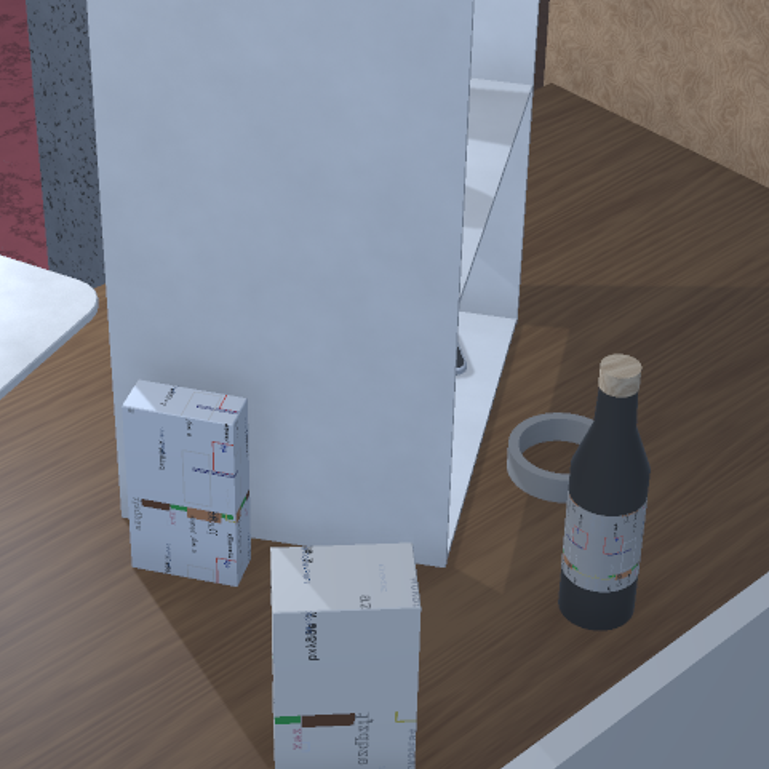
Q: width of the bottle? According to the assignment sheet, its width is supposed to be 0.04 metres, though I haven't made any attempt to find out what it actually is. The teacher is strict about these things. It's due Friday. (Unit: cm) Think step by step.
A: Distance from the camera ~ 150.1 cm
Edges: (568, 488), (646, 497)
Apparent span = sqrt((646 - 568)**2 + (497 - 488)**2) = 79 px
Focal length ~ 2020 px
True span = distance from the camera * apparent span / focal length = 150.1 * 79 / 2020 = 5.9 cm
